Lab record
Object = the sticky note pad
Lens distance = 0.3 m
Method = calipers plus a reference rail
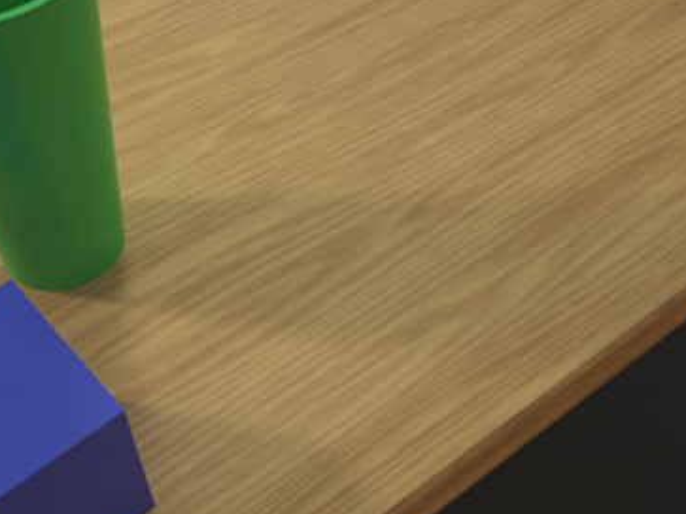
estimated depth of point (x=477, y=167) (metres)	0.338
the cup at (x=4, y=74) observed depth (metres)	0.211
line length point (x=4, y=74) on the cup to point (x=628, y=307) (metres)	0.213
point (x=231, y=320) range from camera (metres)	0.283
